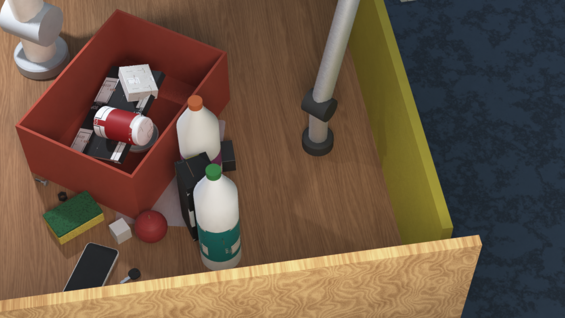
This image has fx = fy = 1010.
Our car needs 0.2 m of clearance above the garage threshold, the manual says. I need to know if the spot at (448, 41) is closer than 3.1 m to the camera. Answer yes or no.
no
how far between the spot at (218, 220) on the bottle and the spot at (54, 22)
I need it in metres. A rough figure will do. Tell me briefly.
Around 0.7 m.
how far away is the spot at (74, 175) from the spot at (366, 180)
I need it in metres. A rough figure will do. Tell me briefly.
Just about 0.7 m.
